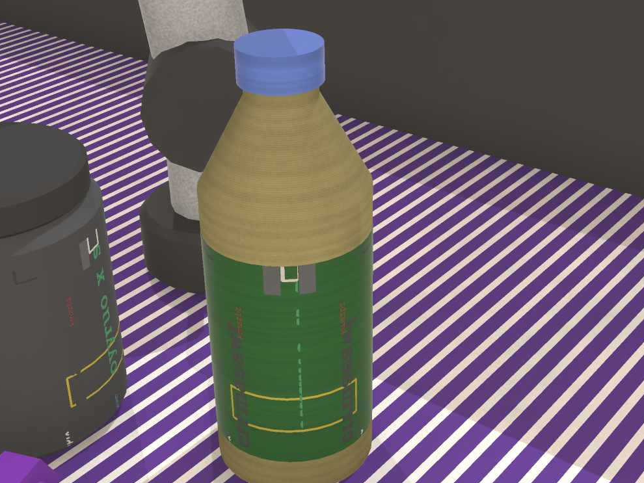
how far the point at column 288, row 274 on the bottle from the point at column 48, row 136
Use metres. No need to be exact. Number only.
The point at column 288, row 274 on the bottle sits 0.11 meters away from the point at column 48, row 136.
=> 0.11
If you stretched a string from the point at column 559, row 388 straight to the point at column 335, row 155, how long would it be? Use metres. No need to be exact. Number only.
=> 0.15
